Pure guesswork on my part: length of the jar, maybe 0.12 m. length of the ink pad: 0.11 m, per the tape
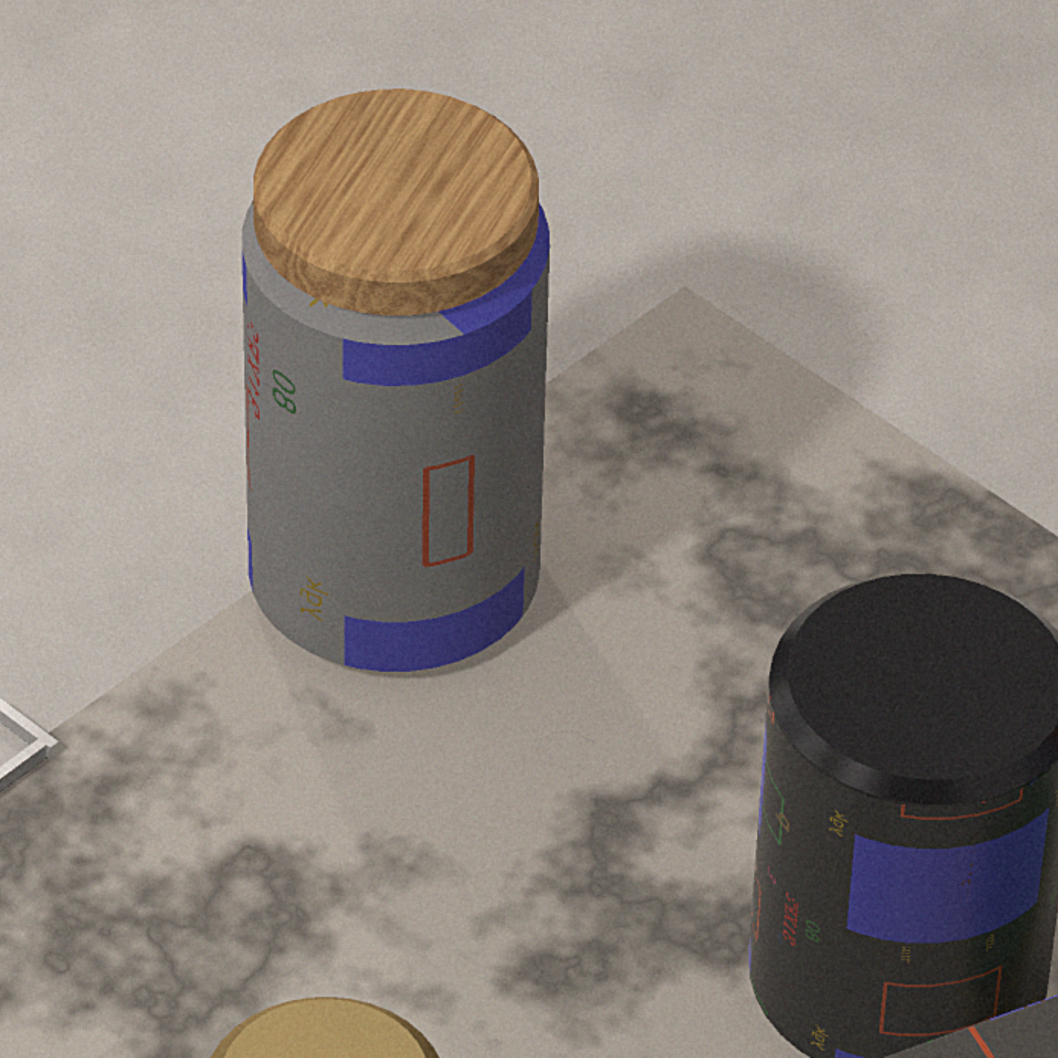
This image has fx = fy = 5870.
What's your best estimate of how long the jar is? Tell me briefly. The overall length of the jar works out to 0.15 m.
